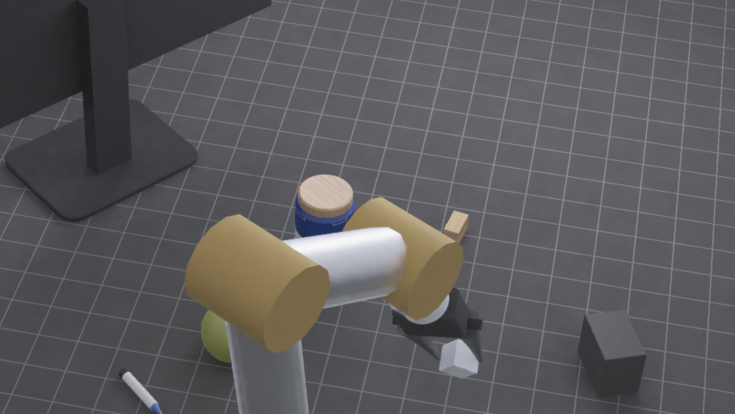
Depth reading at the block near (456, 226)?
2.32 metres
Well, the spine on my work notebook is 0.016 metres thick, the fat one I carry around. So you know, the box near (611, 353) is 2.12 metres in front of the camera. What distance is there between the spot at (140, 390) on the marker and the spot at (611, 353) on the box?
0.55 metres
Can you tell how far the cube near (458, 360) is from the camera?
2 metres
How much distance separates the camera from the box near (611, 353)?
2.12 metres
